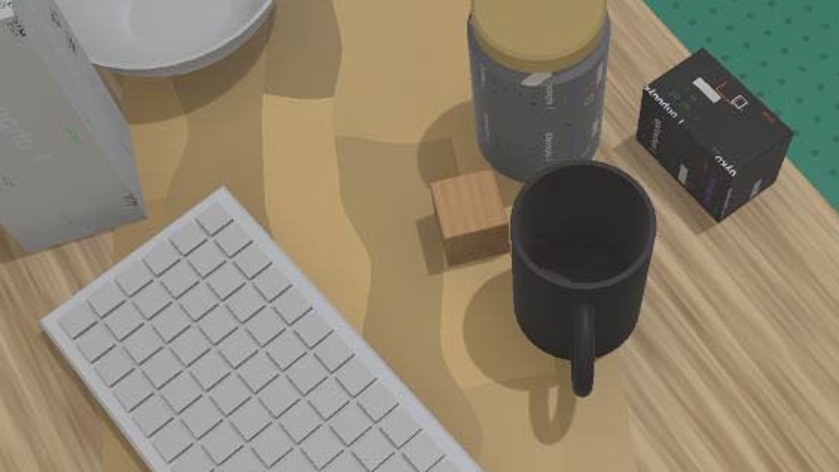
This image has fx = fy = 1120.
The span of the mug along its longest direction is 11.9 centimetres.
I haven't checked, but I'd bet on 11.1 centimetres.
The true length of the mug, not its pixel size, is 11.9 centimetres.
